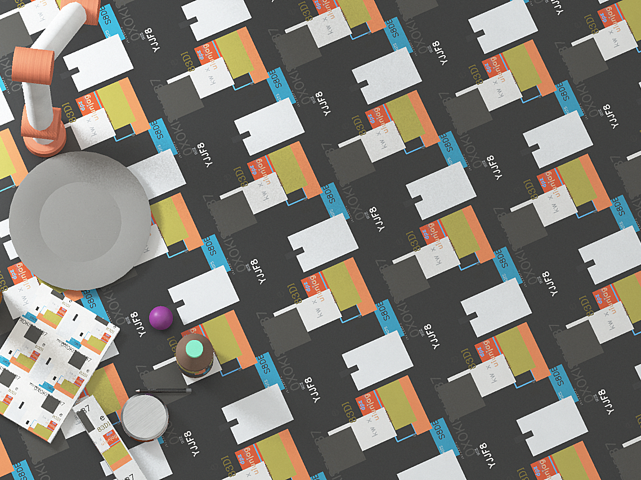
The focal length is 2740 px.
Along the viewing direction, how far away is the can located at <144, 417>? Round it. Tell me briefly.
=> The can located at <144, 417> is at a depth of 4.9 metres.
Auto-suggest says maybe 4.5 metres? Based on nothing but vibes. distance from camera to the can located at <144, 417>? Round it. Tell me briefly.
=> In camera coordinates, the can located at <144, 417> has a depth of 4.9 metres.
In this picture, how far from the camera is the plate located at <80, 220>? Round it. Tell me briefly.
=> The plate located at <80, 220> has a depth from the camera of 5 metres.
